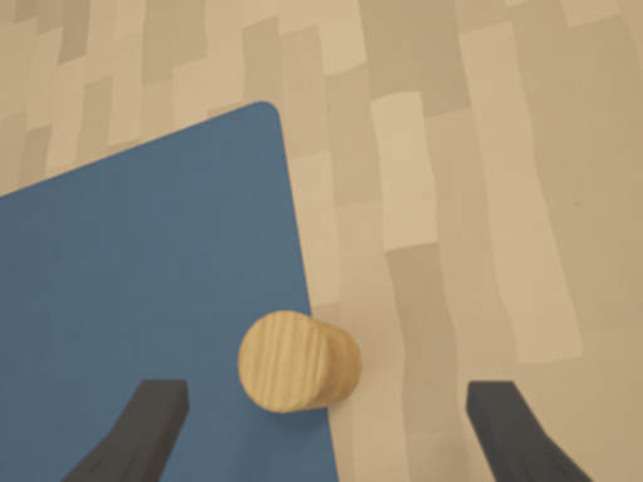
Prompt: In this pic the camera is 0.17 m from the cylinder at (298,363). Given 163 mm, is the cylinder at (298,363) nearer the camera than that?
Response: No.

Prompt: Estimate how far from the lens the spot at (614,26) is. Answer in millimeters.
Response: 210

